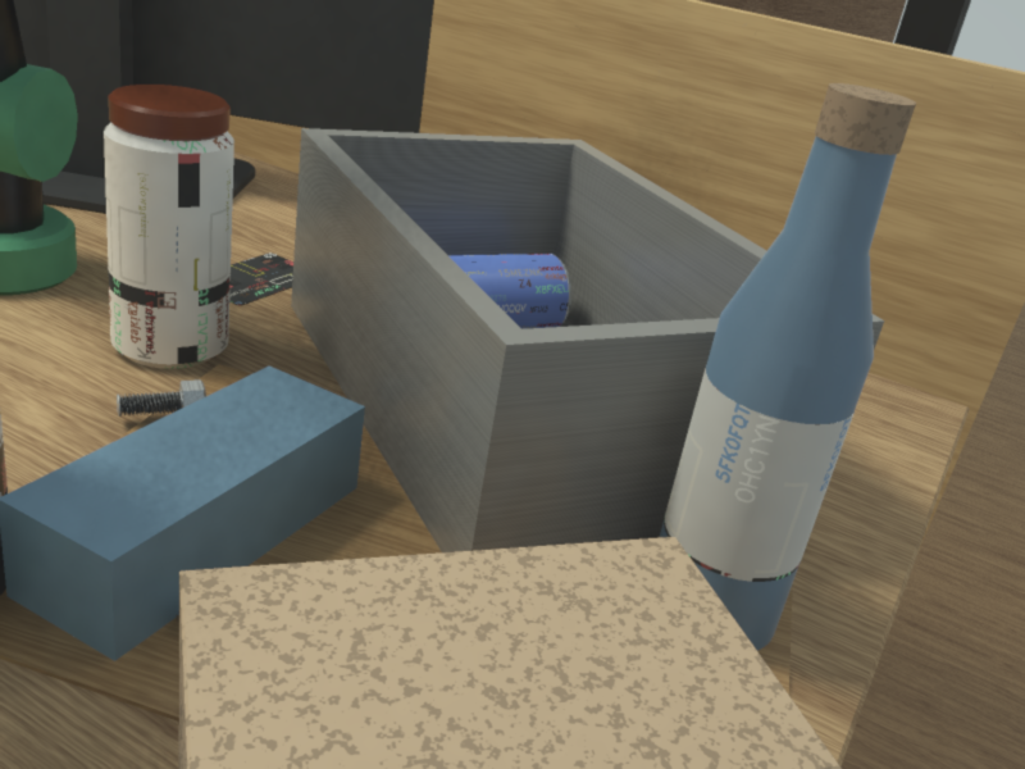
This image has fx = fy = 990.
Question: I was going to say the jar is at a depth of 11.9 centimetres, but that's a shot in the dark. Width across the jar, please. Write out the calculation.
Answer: Depth ≈ 54.3 cm
Edges: (106, 226), (231, 226)
Apparent size = 231 - 106 = 125 px
Real size = depth * apparent size / focal length = 54.3 * 125 / 990 = 6.9 cm
